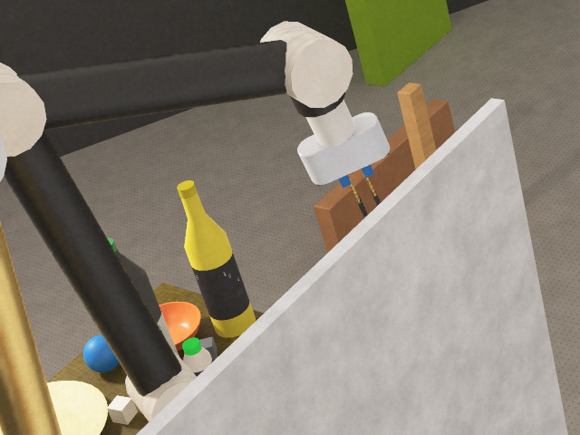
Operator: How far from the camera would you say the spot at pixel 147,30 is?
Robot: 4.54 m
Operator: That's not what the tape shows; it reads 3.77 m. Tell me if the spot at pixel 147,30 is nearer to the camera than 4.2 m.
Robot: Yes
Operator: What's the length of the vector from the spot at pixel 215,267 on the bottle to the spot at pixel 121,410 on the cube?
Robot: 0.24 m
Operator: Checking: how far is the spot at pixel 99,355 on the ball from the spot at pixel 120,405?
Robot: 0.11 m
